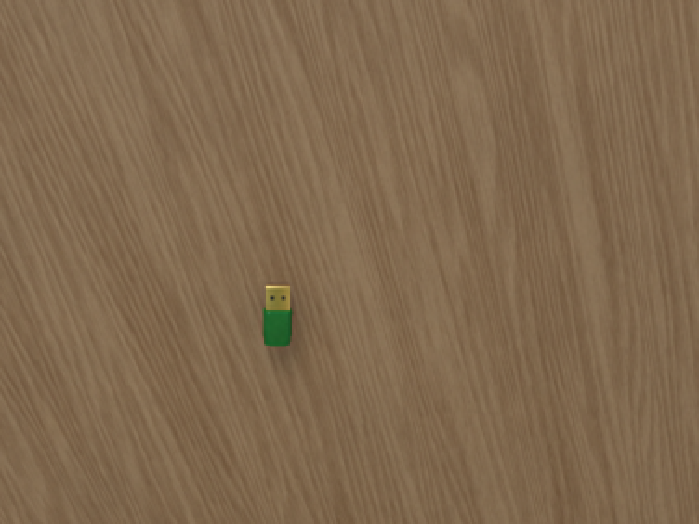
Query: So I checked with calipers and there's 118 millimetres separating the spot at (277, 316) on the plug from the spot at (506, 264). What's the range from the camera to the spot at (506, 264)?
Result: 329 millimetres
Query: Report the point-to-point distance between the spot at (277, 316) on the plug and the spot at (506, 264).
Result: 118 millimetres
